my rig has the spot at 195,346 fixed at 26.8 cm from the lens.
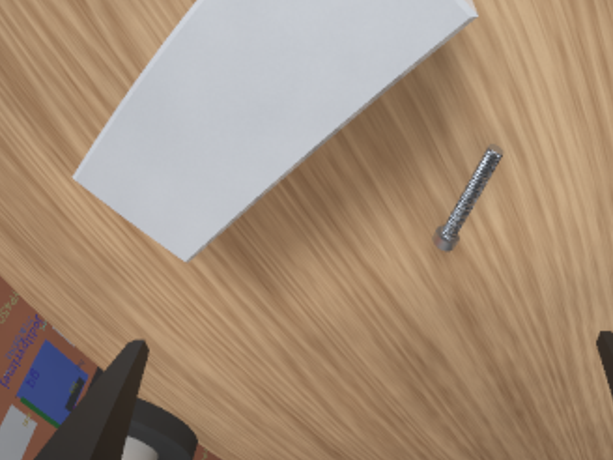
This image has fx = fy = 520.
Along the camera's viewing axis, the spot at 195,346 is 26.8 cm out.
